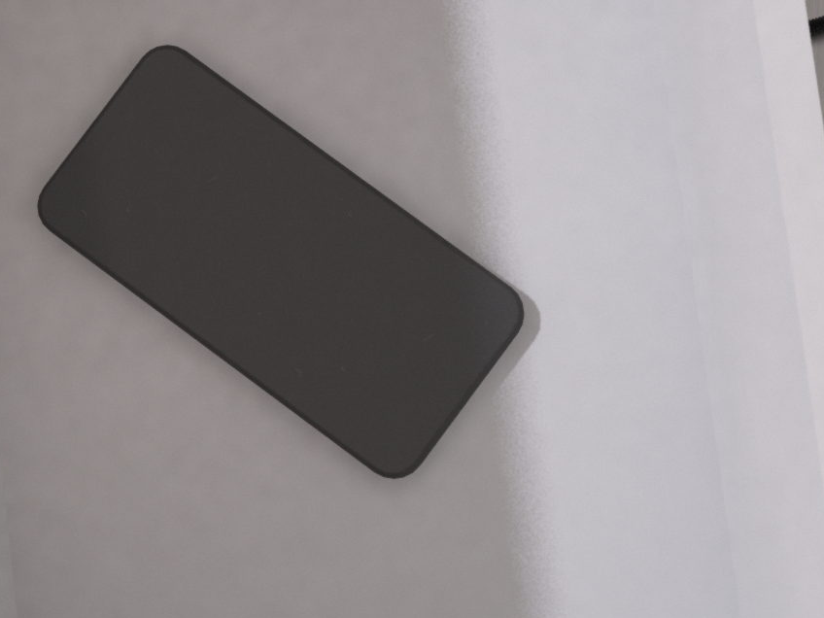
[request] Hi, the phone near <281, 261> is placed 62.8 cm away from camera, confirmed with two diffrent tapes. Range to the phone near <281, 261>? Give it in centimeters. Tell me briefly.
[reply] The camera is 62.8 centimetres from the phone near <281, 261>.
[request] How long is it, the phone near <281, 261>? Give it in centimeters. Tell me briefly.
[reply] 15.7 centimetres end to end.
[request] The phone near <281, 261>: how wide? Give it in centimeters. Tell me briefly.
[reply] 7.6 centimetres
